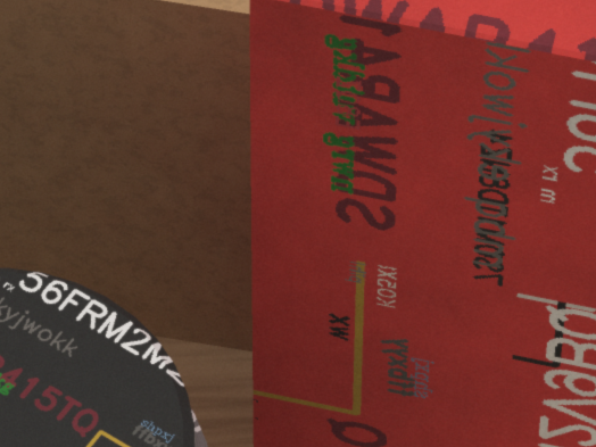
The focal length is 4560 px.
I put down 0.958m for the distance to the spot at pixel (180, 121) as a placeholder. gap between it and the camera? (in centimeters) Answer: 89.9 centimetres
